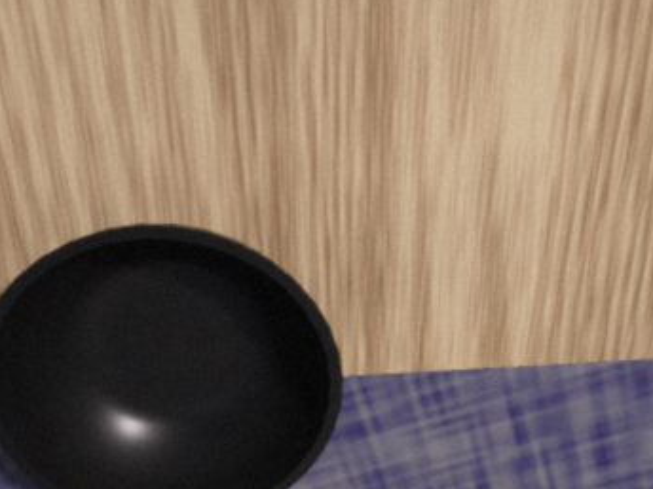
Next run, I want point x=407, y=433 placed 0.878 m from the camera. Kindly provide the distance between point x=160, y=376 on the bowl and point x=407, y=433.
0.073 m
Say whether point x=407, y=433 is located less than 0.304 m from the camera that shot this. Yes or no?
Yes
